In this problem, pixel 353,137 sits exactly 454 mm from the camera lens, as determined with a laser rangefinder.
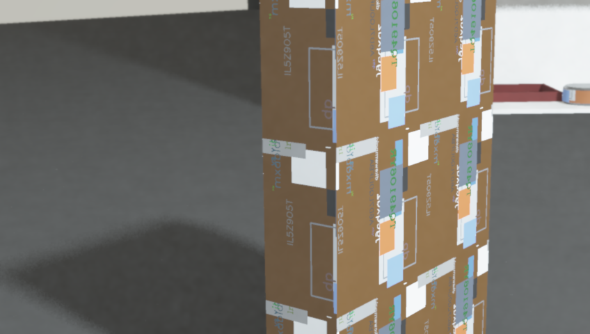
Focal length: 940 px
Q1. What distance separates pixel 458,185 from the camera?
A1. 547 mm

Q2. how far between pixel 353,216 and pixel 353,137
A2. 39 mm

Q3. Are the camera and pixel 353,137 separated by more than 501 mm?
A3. no

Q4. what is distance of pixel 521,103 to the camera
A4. 1581 mm

